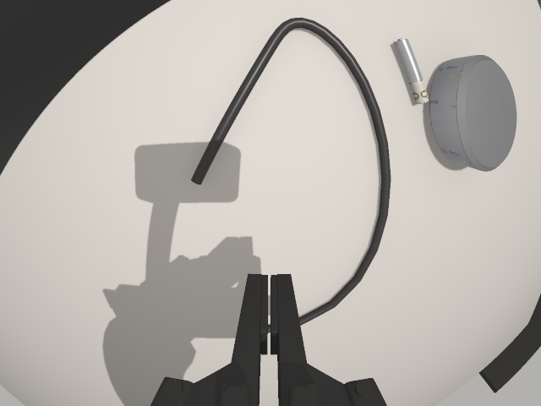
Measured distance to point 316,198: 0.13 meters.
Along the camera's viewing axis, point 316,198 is 0.13 meters out.
